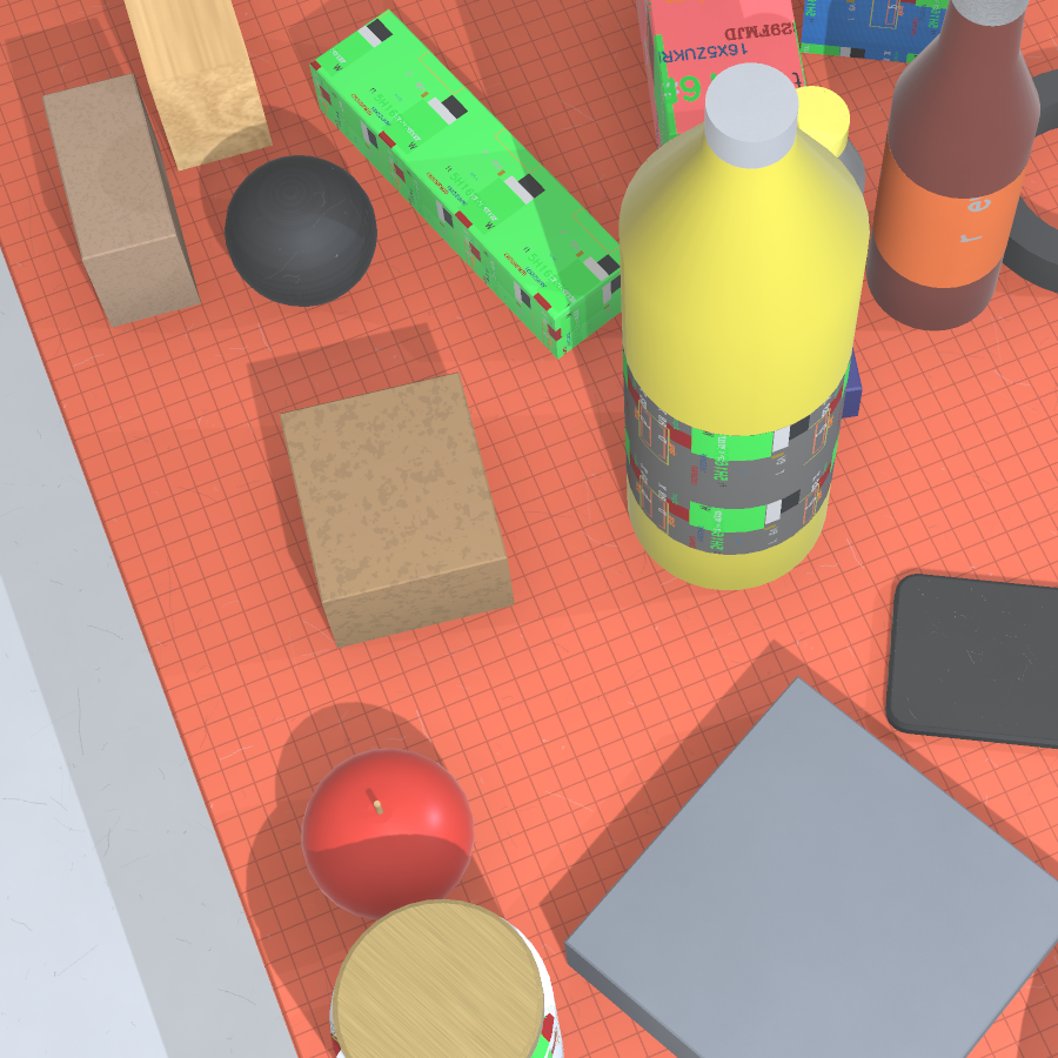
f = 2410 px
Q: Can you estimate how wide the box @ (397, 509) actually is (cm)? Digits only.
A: 7.6
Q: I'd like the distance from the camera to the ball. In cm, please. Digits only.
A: 103.7
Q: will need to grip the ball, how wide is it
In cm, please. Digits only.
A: 6.5
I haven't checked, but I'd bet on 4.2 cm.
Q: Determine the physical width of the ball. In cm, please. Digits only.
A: 6.5
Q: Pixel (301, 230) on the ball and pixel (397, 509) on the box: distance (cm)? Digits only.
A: 13.5
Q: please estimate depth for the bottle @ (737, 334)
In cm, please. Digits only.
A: 82.7
